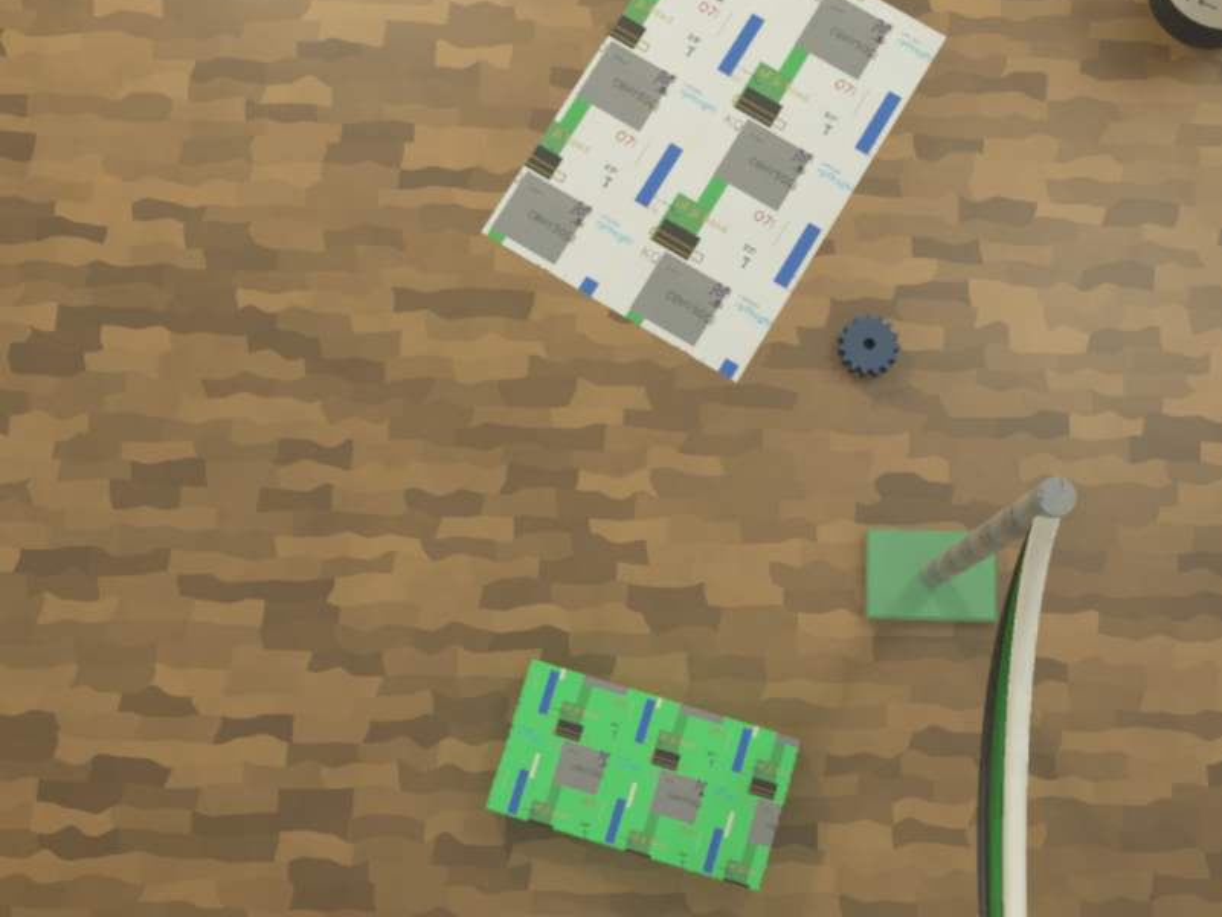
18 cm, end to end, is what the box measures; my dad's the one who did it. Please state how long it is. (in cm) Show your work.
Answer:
True size: about 18.0 cm (as stated)
No estimate is needed, so the answer is 18.0 cm.
